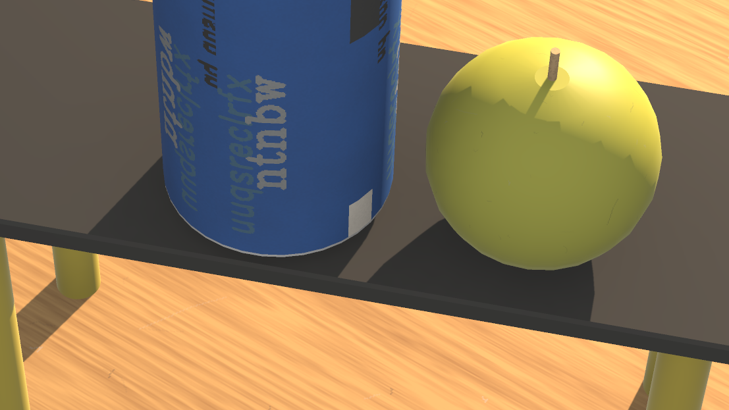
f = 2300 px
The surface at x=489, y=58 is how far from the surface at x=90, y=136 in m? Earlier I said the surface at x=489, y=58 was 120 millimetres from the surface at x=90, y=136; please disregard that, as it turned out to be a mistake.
Measured in 3D, the distance from the surface at x=90, y=136 to the surface at x=489, y=58 is 0.127 meters.
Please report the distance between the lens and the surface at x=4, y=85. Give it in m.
The depth of the surface at x=4, y=85 is 0.687 meters.
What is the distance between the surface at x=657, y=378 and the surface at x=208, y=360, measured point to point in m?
As the crow flies, the surface at x=657, y=378 to the surface at x=208, y=360 is 0.194 meters.
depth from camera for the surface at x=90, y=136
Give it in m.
The surface at x=90, y=136 has a depth from the camera of 0.674 meters.
